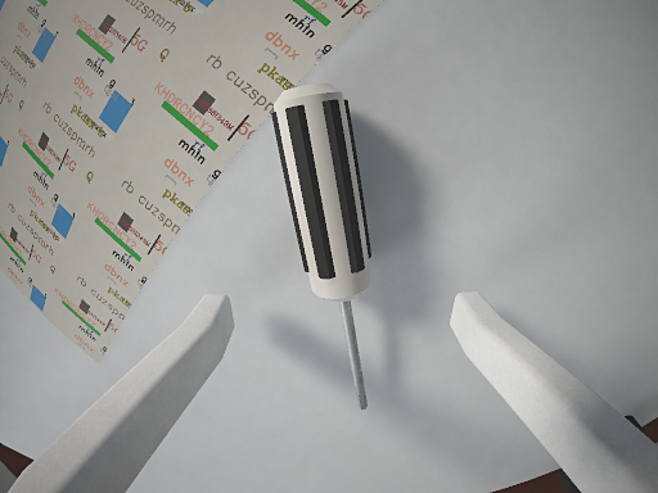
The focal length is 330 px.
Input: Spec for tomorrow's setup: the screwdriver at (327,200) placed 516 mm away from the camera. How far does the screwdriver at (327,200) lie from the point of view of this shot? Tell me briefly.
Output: Approximately 81 mm.
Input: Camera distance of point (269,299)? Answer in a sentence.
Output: It's 113 mm away.
